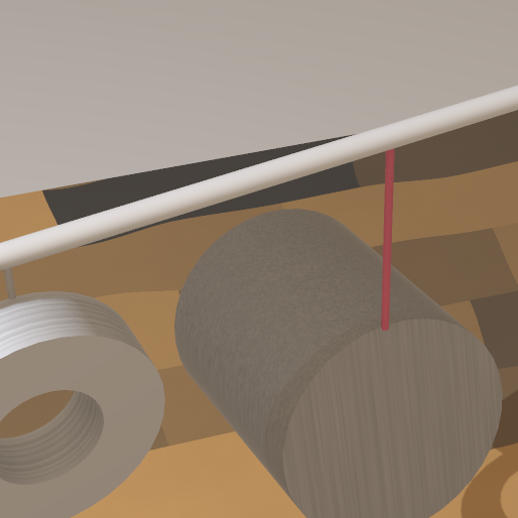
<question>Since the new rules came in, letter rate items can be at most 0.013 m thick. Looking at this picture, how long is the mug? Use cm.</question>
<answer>12 cm.</answer>
